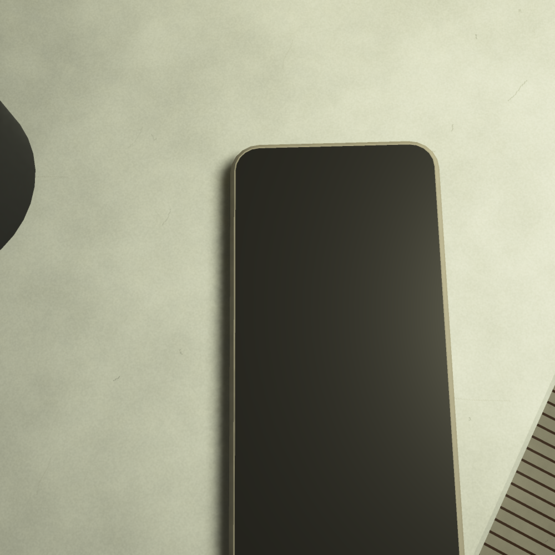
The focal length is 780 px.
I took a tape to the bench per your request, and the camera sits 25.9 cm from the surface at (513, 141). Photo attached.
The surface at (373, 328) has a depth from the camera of 23.8 cm.
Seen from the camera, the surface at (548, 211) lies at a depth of 25.3 cm.
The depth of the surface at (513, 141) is 25.9 cm.
